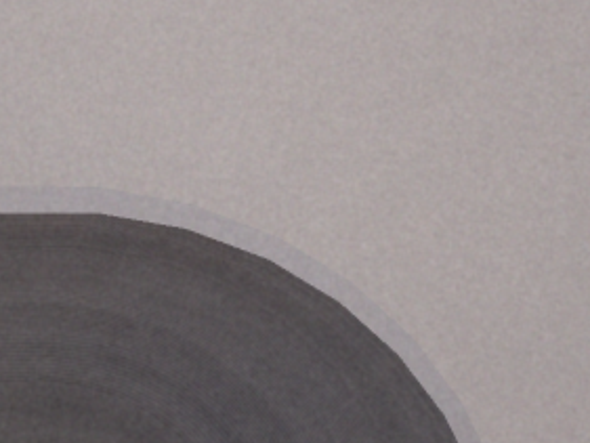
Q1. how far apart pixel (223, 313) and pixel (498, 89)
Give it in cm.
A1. Approx. 7.3 cm

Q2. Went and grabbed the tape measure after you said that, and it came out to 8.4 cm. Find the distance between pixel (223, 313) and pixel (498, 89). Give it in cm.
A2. 8.4 cm

